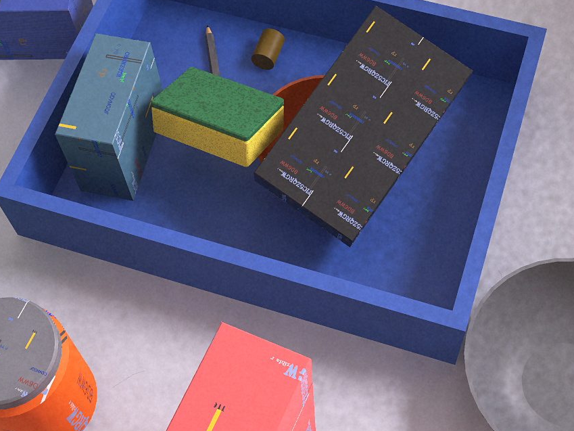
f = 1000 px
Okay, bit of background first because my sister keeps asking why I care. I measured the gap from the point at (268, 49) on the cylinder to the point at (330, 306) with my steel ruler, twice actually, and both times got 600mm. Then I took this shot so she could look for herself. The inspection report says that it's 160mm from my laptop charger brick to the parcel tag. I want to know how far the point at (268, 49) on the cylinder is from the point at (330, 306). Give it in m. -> 0.6
